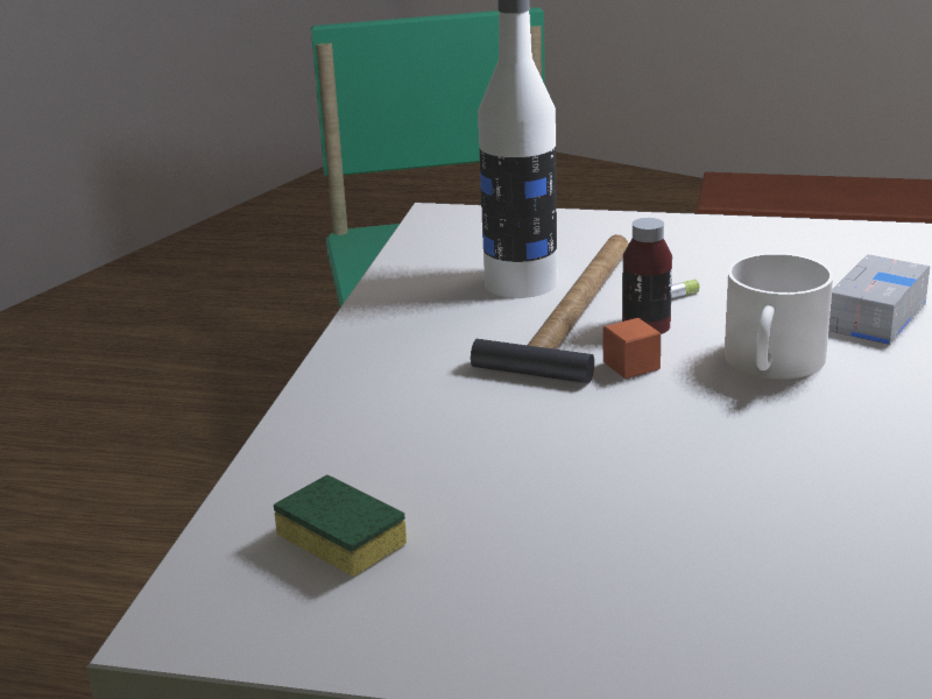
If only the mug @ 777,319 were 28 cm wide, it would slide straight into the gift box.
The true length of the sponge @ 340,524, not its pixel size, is 9.3 cm.
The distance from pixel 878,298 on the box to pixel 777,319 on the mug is 13.3 cm.
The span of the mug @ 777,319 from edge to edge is 8.9 cm.
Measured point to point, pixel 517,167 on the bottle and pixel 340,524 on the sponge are 48.1 cm apart.
